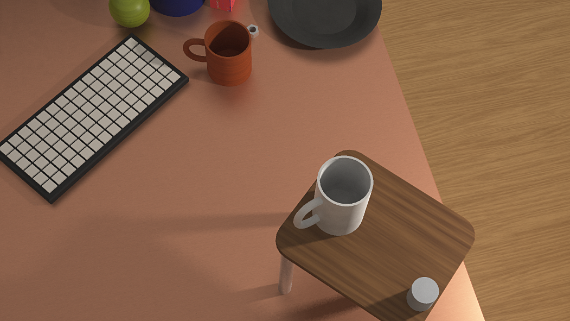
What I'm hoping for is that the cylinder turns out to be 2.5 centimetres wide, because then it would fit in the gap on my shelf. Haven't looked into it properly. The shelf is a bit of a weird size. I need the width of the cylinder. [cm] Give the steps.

Distance from the camera ≈ 89.8 cm
Edges: (411, 286), (434, 301)
Apparent size = √((434 - 411)² + (301 - 286)²) = 27 px
Focal length ≈ 740 px
Real size = distance from the camera × apparent size / focal length = 89.8 × 27 / 740 = 3.3 cm
